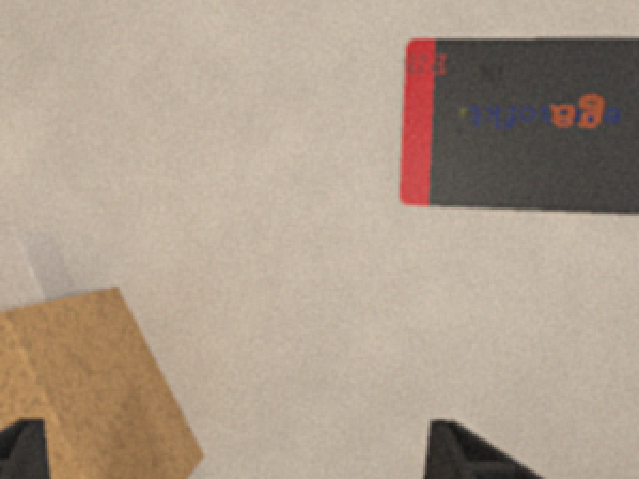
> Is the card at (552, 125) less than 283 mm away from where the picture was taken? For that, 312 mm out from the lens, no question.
No.
